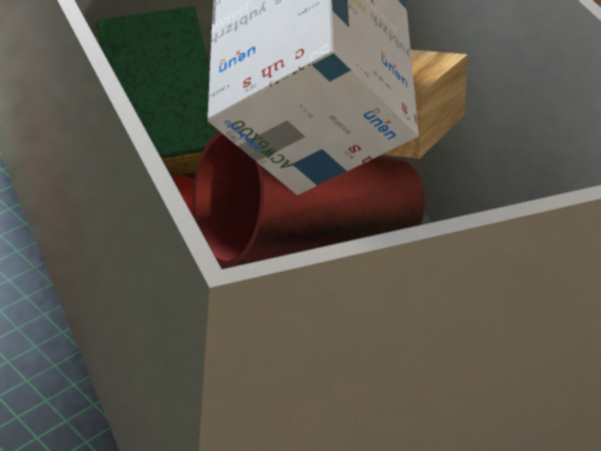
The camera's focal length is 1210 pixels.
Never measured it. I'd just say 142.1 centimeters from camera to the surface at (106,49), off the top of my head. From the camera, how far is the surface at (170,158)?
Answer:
71.9 centimeters
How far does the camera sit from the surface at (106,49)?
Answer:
72.8 centimeters
